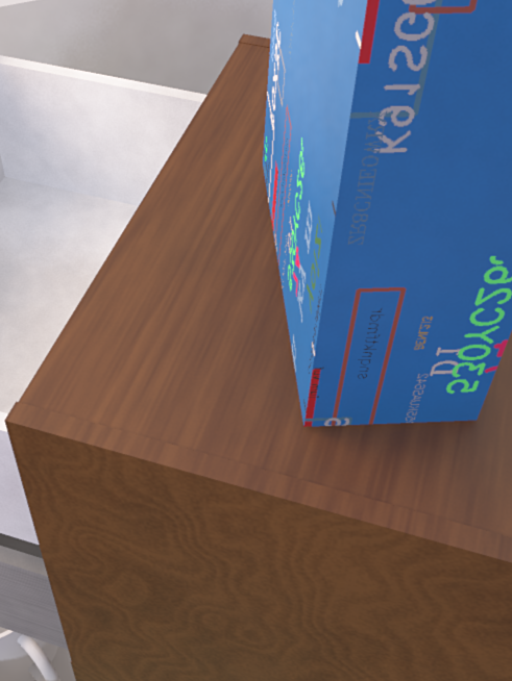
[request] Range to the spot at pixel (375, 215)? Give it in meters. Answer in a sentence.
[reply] The spot at pixel (375, 215) sits about 0.233 metres away.
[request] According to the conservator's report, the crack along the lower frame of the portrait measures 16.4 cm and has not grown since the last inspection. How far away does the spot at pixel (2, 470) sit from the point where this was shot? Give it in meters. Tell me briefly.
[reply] Roughly 0.35 metres from the viewpoint.
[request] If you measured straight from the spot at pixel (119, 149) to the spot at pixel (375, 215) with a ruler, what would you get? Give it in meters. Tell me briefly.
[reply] Around 0.327 metres.
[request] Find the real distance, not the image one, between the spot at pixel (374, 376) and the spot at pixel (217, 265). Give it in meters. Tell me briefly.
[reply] Roughly 0.099 metres.
